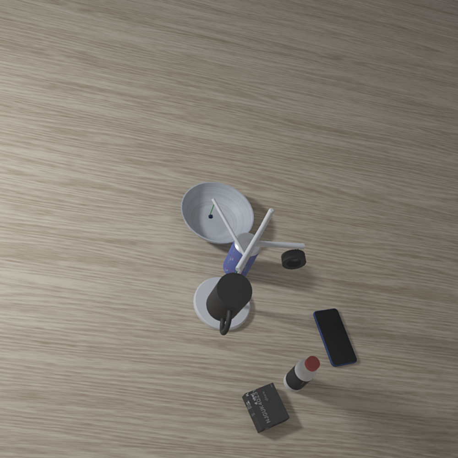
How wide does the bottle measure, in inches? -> 1.8 in.
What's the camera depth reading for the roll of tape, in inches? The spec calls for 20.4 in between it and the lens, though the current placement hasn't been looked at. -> 44 in.
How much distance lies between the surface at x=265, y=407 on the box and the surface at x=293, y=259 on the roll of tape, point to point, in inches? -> 13 in.
